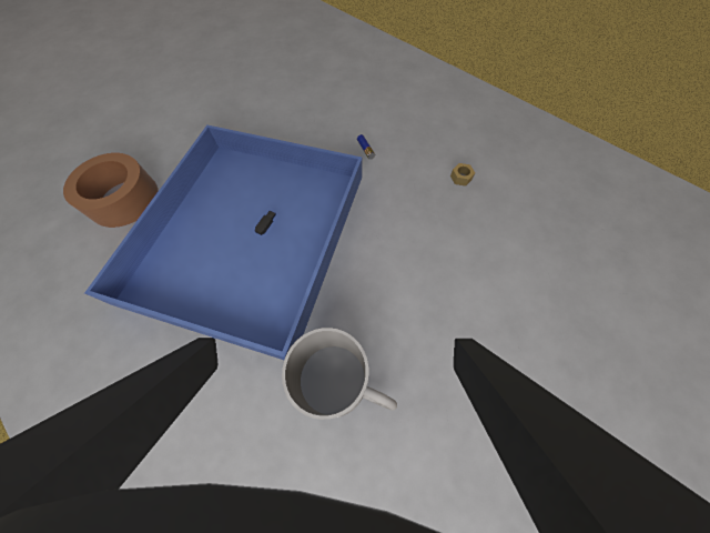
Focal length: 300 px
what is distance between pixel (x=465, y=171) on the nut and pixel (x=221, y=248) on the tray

around 0.416 meters

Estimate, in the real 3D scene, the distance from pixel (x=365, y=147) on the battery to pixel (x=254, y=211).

around 0.222 meters

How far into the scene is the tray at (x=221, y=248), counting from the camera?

around 0.459 meters

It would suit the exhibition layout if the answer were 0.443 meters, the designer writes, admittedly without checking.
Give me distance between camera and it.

around 0.459 meters

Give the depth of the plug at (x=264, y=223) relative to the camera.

around 0.465 meters

